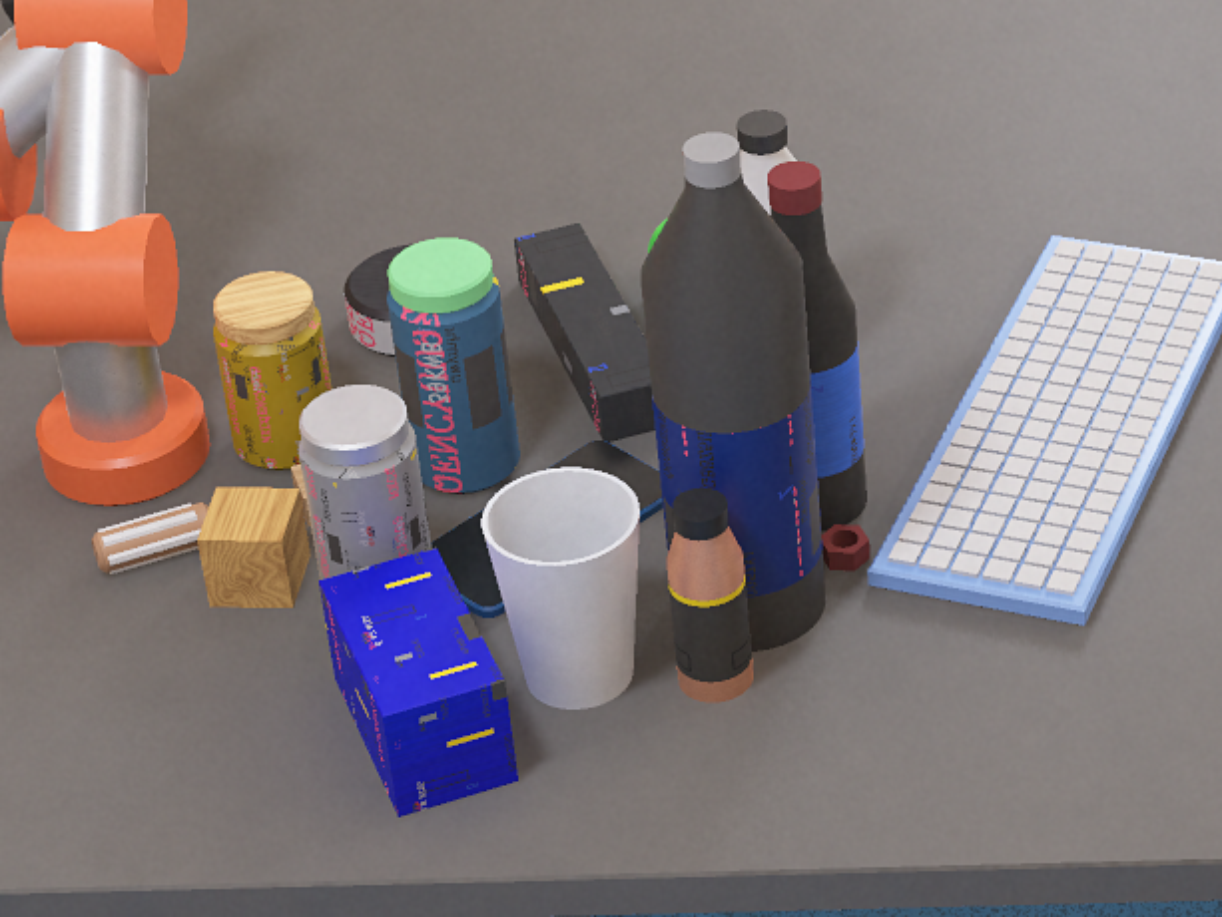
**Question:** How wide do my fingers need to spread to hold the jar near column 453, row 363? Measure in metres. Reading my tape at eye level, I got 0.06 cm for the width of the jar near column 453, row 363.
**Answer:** Roughly 0.06 m. The 0.06 cm figure must have the wrong number or unit.

